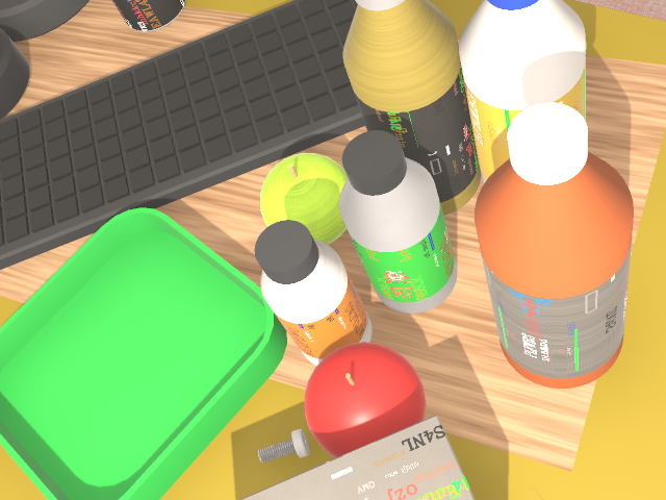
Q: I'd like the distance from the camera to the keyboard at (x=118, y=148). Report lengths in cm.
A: 62.1 cm
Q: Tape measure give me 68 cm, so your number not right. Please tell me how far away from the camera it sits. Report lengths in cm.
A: 68 cm
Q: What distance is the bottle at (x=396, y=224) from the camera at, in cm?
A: 48.3 cm
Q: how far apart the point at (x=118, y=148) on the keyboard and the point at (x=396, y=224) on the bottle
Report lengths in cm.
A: 29 cm
